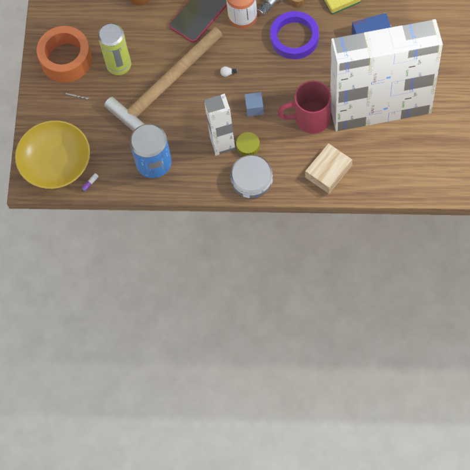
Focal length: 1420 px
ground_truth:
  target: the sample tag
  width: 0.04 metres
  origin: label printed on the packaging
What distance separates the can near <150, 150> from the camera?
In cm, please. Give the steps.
Actual size ≈ 7.2 cm
Edge pixels: (132, 155), (168, 146)
Size in pixels = sqrt((168 - 132)^2 + (155 - 146)^2) = 37 px
Distance from the camera = focal length * actual size / size in pixels = 1420 * 7.2 / 37 = 276.3 cm
